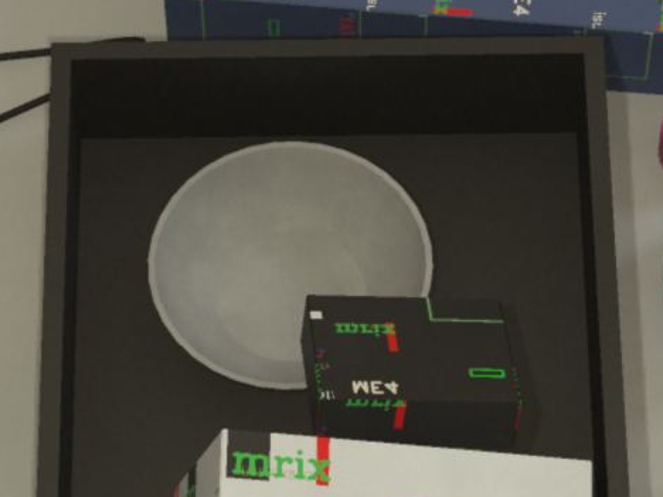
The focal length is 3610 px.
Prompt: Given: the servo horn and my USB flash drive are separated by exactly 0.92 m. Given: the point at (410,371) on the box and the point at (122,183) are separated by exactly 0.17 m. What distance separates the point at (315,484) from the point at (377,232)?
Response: approximately 0.18 m

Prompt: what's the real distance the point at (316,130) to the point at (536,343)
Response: approximately 0.12 m

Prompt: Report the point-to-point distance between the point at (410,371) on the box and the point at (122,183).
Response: 0.17 m

